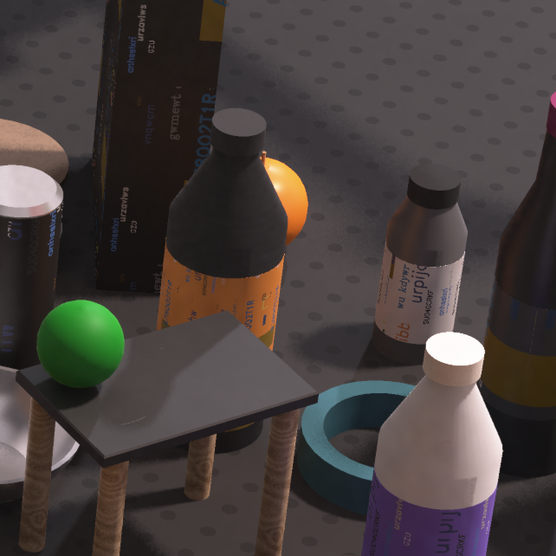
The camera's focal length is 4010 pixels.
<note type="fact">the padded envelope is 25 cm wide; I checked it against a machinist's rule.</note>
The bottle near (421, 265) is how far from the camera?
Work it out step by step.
True size ~ 4.6 cm
Opposite edges: (382, 258), (461, 269)
Size in pixels = sqrt((461 - 382)**2 + (269 - 258)**2) = 80 px
Distance from the camera = focal length * true size / size in pixels = 4010 * 4.6 / 80 = 230.6 cm
